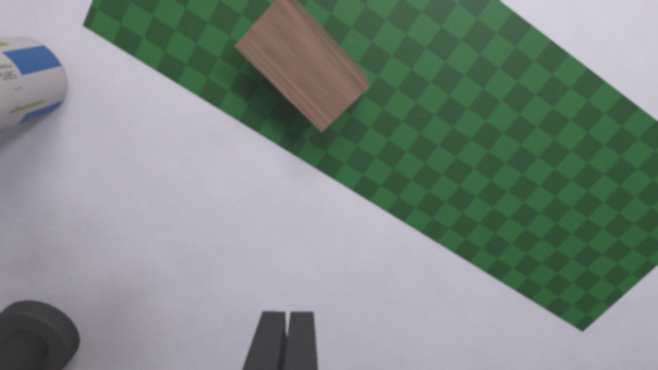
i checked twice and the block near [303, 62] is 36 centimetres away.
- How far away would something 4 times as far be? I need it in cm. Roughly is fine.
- That would be 144 centimetres.
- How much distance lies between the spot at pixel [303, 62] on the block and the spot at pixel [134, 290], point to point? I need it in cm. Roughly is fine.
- 36 centimetres
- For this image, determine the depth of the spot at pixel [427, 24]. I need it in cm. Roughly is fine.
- The camera is 41 centimetres from the spot at pixel [427, 24].
